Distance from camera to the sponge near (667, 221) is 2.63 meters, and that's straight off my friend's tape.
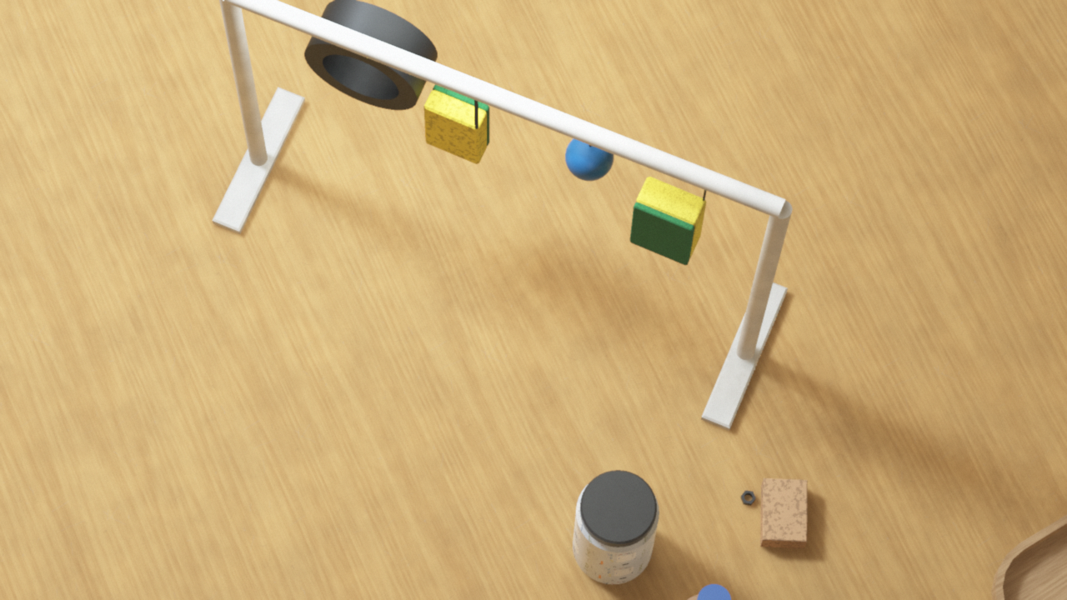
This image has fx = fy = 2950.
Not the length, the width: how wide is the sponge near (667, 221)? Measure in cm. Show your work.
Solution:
Depth = 263.0 cm (your figure)
Opposite edges: (633, 206), (700, 234)
Size in pixels = sqrt((700 - 633)^2 + (234 - 206)^2) = 73 px
Actual size = depth * size in pixels / focal length = 263.0 * 73 / 2950 = 6.5 cm
